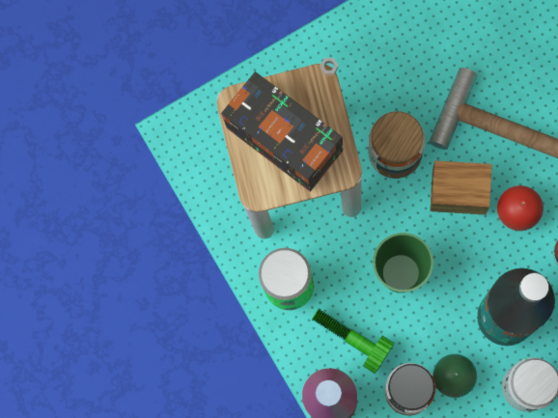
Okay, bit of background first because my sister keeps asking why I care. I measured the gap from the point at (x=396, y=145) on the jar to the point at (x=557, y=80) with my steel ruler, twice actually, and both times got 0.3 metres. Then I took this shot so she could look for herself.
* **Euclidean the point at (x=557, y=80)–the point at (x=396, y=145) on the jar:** 0.3 metres
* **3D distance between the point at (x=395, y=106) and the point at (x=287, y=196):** 0.3 metres
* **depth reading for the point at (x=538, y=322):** 1.8 metres
